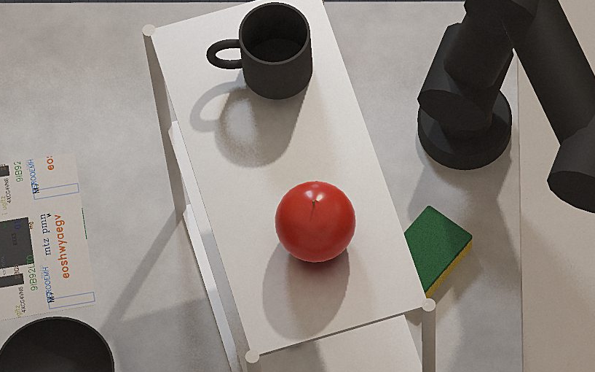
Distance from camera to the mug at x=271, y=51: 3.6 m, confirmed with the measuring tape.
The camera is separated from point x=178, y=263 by 4.05 m.
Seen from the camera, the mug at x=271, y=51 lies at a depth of 3.6 m.
